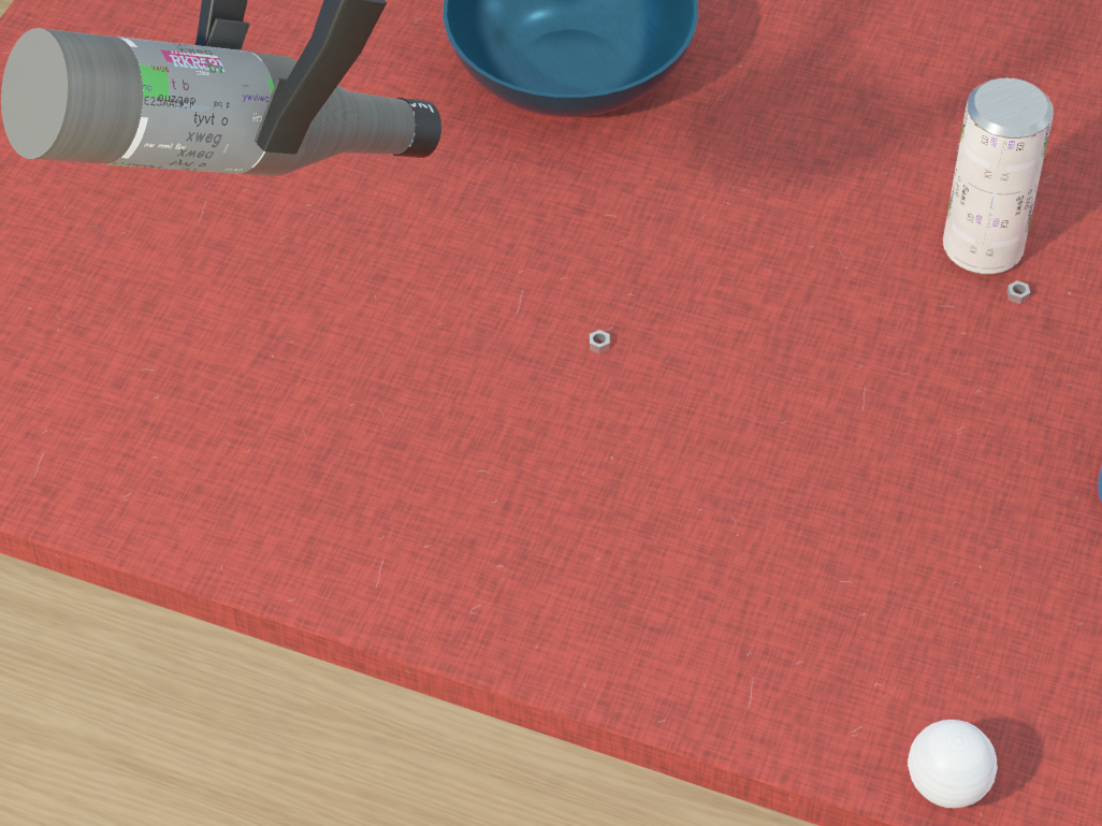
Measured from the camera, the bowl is 1.76 m away.
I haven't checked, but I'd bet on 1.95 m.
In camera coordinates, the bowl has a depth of 1.76 m.
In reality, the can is 0.05 m wide.
